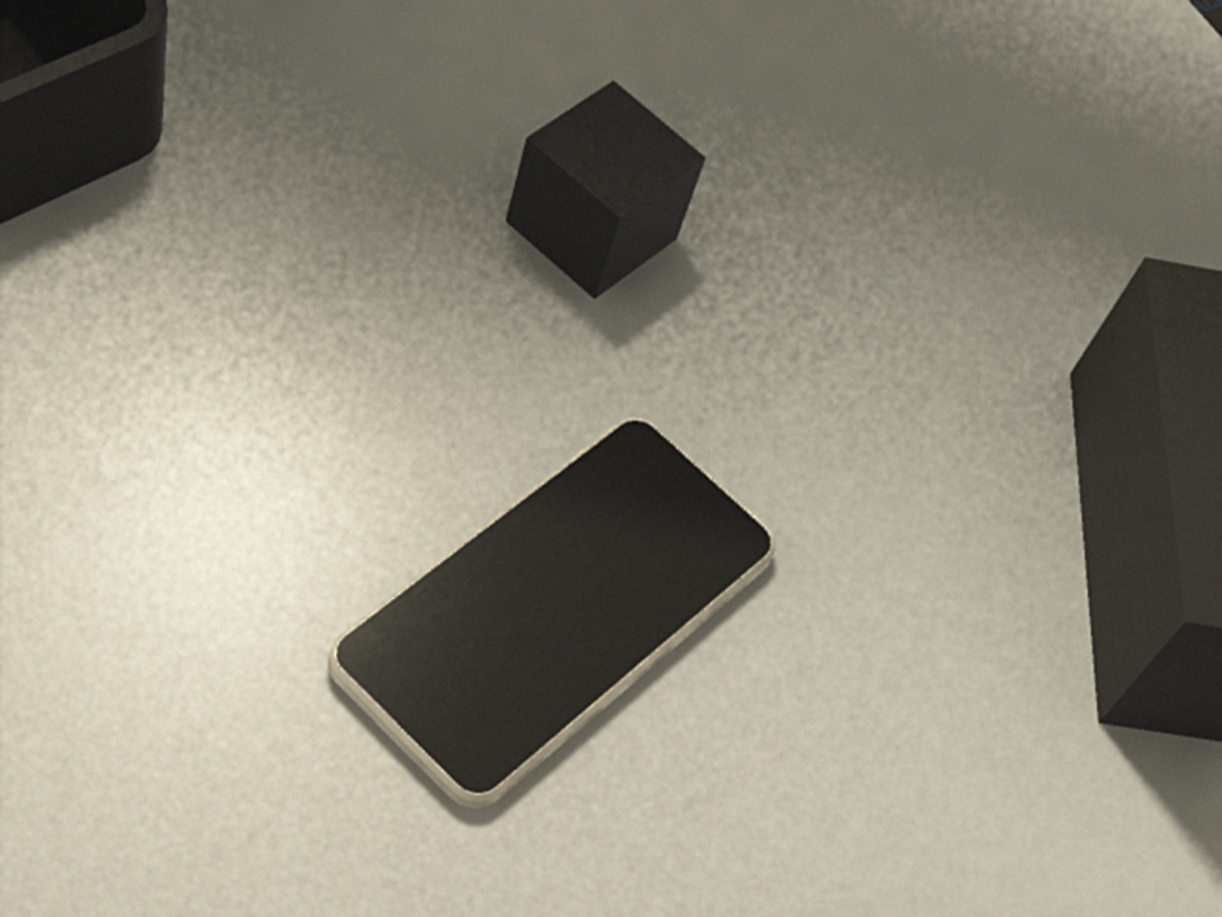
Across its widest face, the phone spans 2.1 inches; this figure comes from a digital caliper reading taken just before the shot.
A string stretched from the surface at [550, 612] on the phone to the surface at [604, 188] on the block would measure 4.5 inches.
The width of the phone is 2.1 inches.
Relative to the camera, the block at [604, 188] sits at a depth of 21.6 inches.
